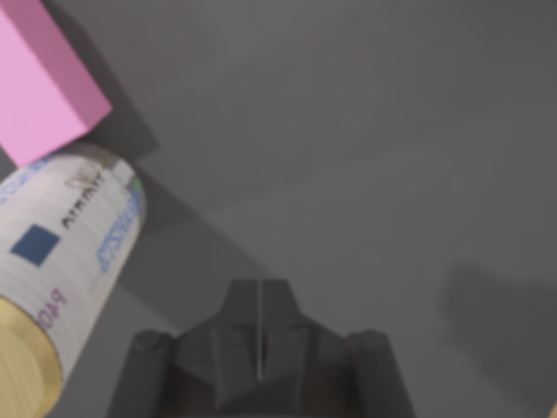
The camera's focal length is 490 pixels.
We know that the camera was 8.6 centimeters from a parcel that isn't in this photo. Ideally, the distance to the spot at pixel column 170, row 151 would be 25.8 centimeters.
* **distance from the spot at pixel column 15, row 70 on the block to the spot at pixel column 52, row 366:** 11.8 centimeters
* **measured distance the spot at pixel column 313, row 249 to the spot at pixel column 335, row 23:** 12.1 centimeters
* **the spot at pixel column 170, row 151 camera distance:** 24.7 centimeters
